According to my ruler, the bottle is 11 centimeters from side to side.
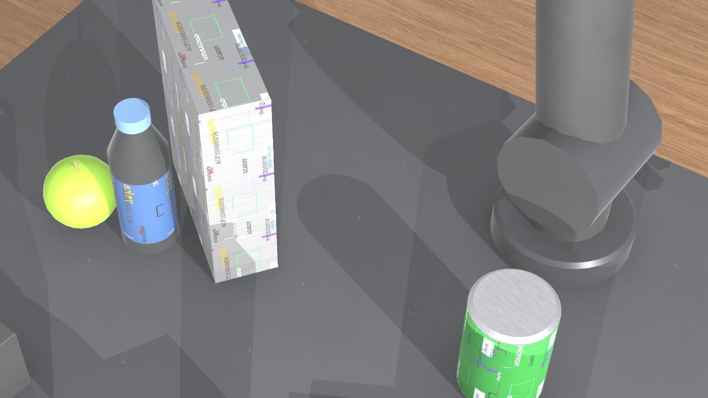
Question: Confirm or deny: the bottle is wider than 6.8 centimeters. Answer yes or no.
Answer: yes

